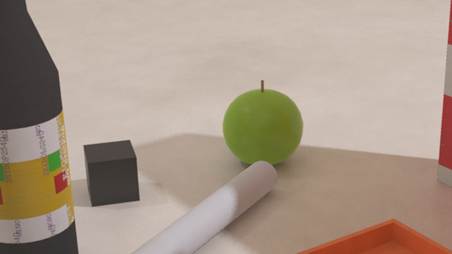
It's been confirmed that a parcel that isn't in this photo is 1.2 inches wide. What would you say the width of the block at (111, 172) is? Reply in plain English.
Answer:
It measures about 1.5 inches.
